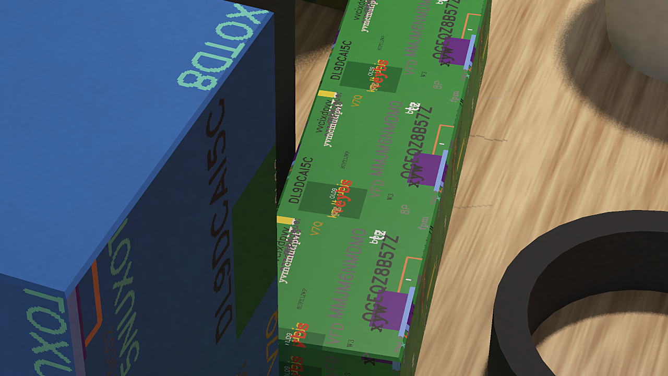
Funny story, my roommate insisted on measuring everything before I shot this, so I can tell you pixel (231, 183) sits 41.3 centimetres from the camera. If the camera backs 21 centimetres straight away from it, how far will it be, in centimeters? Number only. 62.3
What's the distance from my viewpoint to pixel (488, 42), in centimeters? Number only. 68.4
